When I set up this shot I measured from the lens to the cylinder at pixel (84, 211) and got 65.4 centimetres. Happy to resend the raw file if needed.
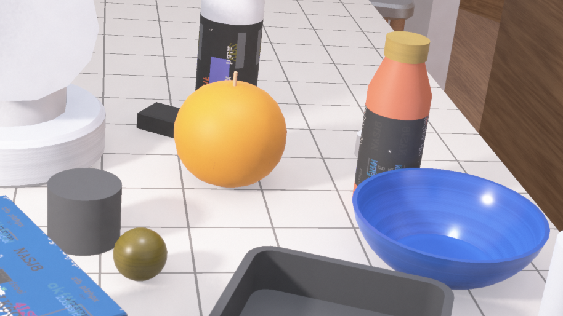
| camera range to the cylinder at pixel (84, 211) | 65.4 centimetres |
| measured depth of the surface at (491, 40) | 362.1 centimetres |
